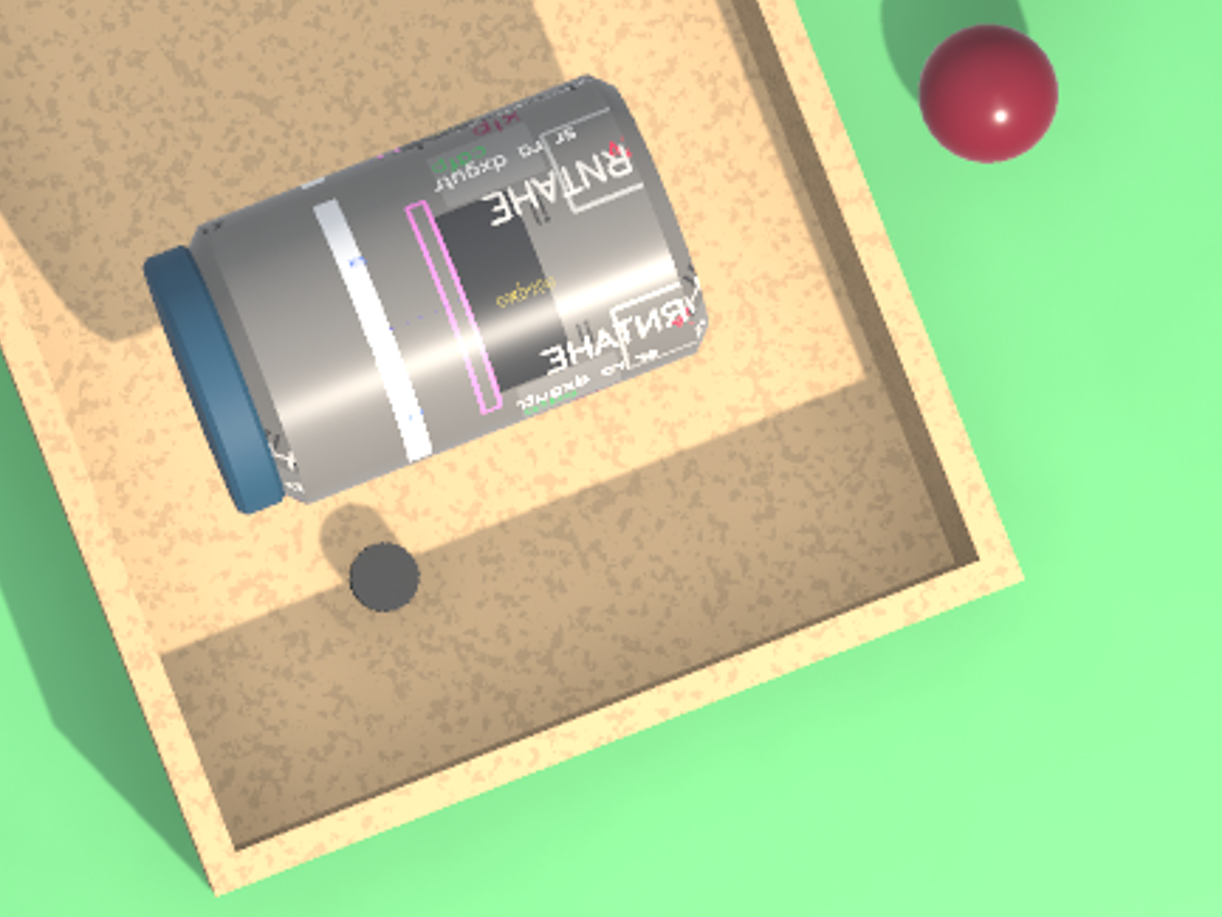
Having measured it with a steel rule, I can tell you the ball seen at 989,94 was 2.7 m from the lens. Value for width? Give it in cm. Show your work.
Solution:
Distance ≈ 270.0 cm, as given
Opposite edges: (926, 62), (1047, 122)
Apparent size = √((1047 − 926)² + (122 − 62)²) = 135 px
Focal length ≈ 8770 px
True size = distance × apparent size ÷ focal length = 270.0 × 135 ÷ 8770 = 4.2 cm
